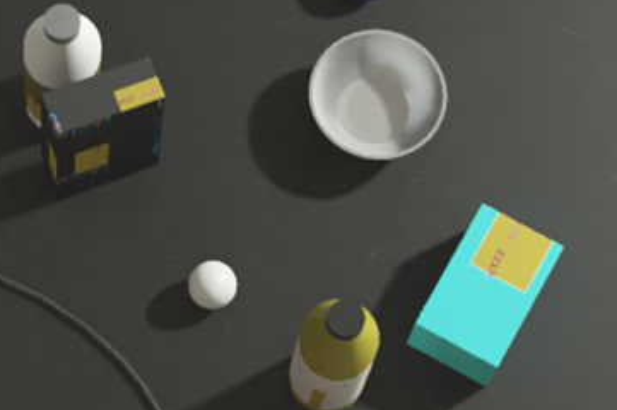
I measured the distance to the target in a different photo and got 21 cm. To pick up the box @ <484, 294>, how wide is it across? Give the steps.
Distance ≈ 239.1 cm
Edge pixels: (445, 273), (524, 316)
Span in pixels = sqrt((524 - 445)^2 + (316 - 273)^2) = 90 px
Focal length ≈ 2920 px
True span = distance * span in pixels / focal length = 239.1 * 90 / 2920 = 7.4 cm
